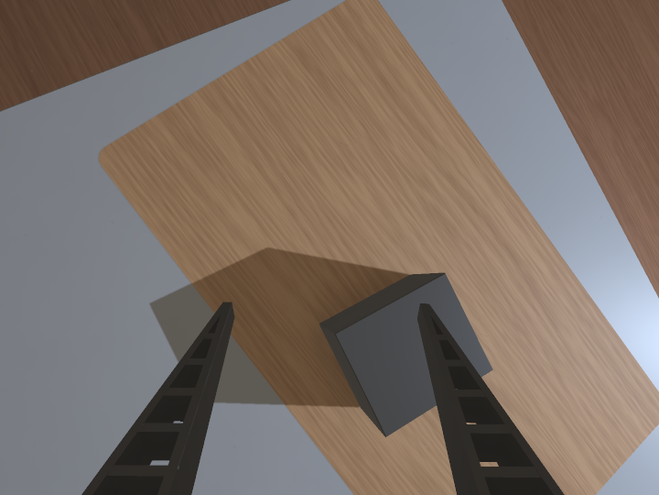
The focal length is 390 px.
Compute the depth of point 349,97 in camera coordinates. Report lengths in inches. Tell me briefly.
That's 15.7 inches.
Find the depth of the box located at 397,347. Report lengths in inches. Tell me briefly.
The depth is 12.1 inches.
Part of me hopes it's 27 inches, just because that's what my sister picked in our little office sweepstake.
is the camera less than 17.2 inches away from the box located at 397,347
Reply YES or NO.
YES.
